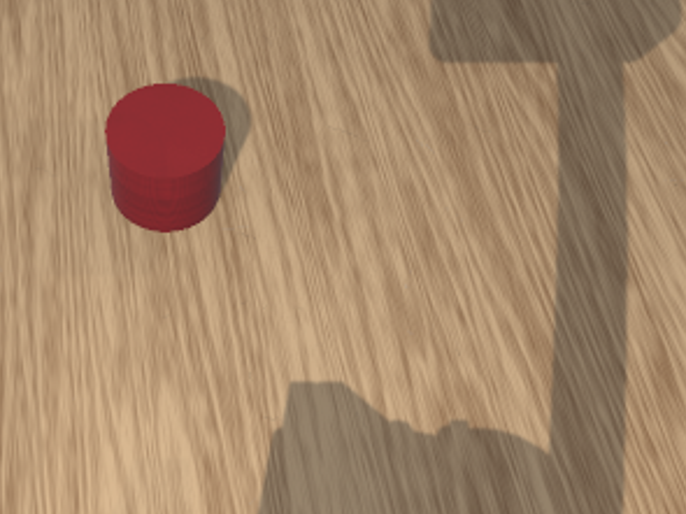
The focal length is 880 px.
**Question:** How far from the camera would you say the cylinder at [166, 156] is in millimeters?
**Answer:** 278

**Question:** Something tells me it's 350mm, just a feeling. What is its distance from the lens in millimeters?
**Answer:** 278

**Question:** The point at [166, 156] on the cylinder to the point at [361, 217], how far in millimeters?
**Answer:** 75

